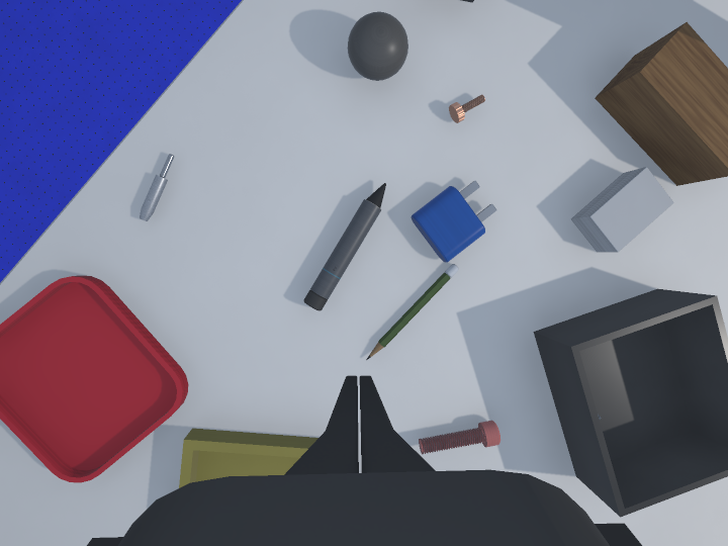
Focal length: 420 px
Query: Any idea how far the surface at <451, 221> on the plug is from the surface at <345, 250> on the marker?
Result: 8.1 centimetres.
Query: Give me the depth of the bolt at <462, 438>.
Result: 32.7 centimetres.
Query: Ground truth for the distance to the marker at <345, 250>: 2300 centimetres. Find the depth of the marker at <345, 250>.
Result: 2300 centimetres can't be right. It looks like about 31.1 centimetres.
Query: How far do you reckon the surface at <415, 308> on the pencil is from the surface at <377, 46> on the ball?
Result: 18.6 centimetres.
